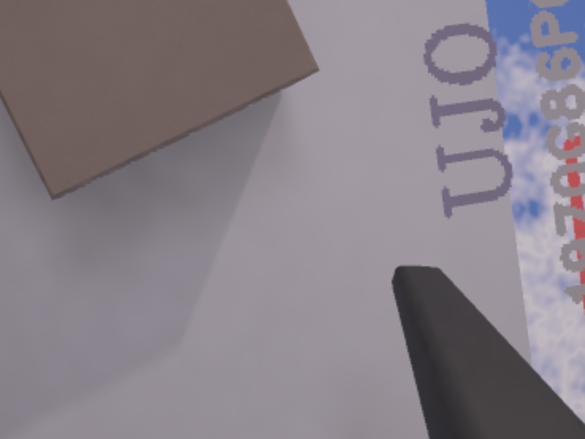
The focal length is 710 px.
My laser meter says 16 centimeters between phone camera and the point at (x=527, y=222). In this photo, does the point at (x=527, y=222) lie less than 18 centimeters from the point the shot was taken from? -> yes
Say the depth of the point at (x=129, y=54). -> 11 centimeters
